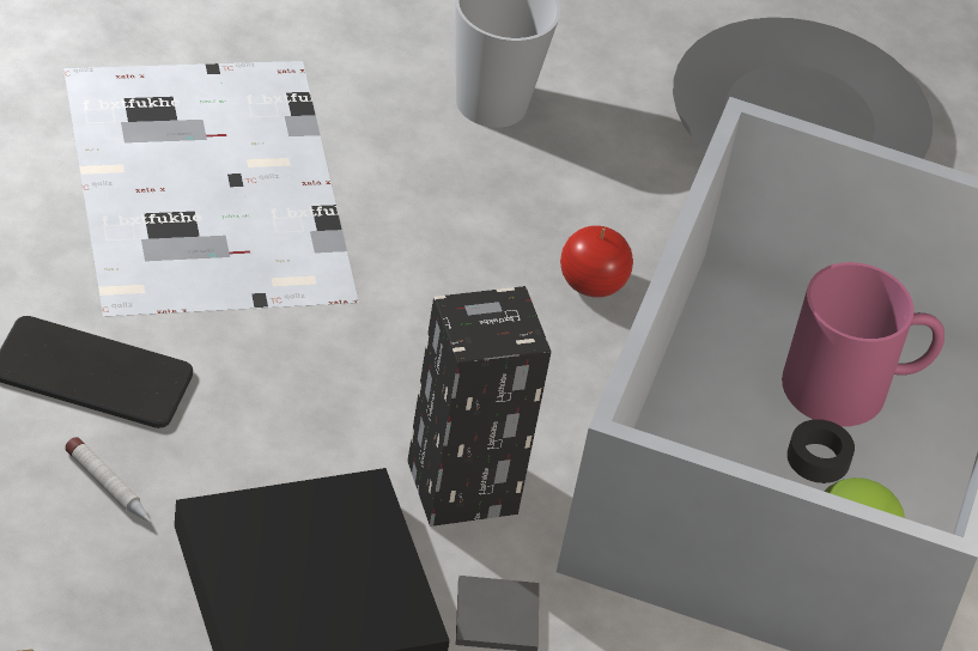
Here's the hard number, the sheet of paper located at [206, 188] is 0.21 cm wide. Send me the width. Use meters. Roughly 0.21 m. The 0.21 cm figure must have the wrong number or unit.
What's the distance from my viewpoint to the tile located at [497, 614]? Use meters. about 2.3 m
